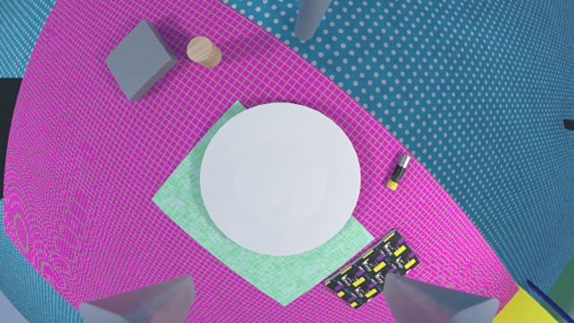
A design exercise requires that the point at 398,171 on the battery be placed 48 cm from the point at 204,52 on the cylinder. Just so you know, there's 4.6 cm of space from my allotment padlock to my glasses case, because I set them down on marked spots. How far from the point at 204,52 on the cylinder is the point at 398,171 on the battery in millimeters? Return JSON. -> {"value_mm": 364}
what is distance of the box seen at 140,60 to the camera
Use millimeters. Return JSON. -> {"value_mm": 323}
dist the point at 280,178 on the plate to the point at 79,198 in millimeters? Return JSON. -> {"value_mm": 458}
